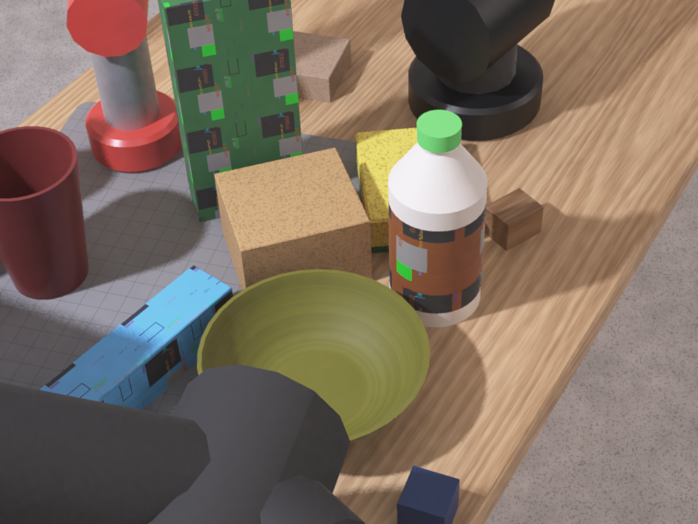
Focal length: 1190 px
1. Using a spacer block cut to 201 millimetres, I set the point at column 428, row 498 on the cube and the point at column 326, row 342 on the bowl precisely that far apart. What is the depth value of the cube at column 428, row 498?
880 millimetres.
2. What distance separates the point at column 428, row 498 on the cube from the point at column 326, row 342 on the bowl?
201 millimetres.
